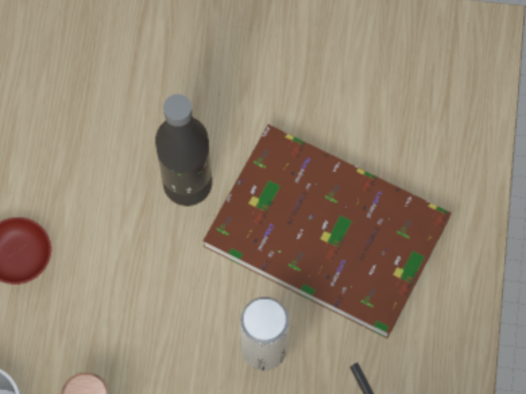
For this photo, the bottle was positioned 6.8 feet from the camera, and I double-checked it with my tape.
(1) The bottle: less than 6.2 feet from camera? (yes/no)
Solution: No.
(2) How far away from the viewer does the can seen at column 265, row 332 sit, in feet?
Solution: Approx. 6.7 feet.
